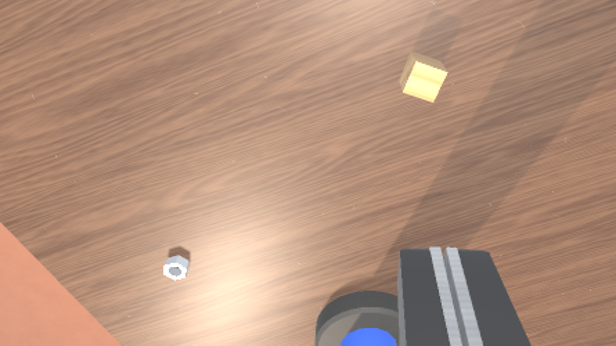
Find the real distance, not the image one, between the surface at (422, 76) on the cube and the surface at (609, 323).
12.1 in
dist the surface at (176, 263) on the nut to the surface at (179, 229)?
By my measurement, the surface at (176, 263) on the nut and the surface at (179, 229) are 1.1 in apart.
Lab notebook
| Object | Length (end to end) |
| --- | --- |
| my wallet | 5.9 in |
1.1 in
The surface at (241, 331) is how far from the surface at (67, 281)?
5.7 in
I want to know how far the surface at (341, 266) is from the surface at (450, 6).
8.4 in
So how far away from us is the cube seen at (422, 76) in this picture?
10 in
